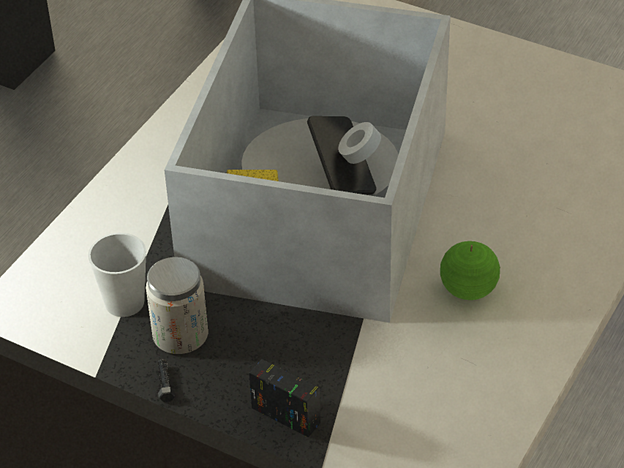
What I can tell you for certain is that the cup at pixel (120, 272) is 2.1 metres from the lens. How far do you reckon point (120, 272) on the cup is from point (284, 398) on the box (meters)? 0.28 metres.
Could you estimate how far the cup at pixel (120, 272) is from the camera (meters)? 2.1 metres.
